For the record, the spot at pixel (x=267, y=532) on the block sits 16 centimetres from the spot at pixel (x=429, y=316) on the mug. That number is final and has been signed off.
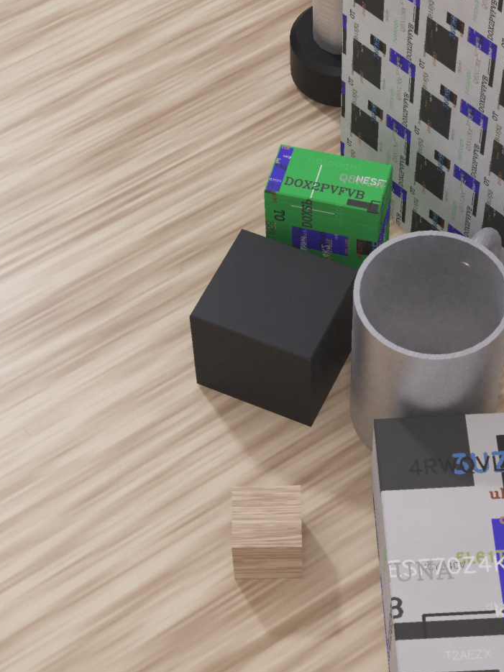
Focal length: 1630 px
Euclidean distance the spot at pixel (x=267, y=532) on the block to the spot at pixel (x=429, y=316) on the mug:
16 centimetres
